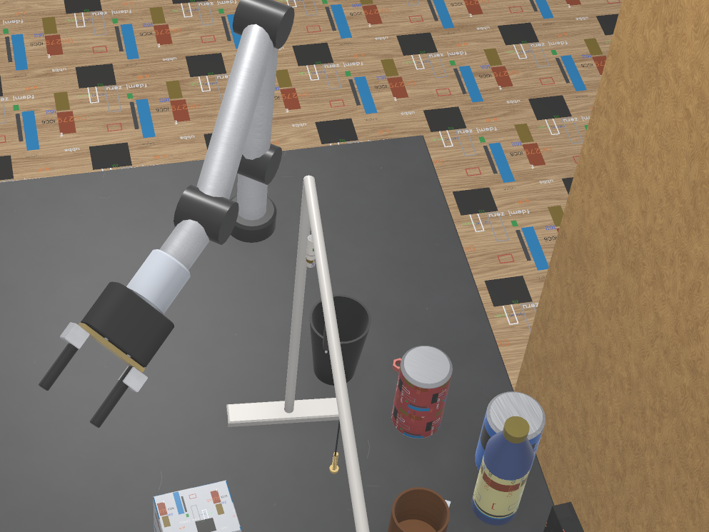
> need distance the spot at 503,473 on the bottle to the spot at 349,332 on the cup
About 1 foot apart.
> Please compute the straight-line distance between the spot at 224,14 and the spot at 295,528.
~7.3 feet
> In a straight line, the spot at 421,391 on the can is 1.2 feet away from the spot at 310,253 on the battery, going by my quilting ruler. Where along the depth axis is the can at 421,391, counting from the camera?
6.7 feet.
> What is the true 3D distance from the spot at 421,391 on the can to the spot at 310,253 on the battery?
You said it's 1.2 feet.
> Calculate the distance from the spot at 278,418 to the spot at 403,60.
Straight line: 6.8 feet.
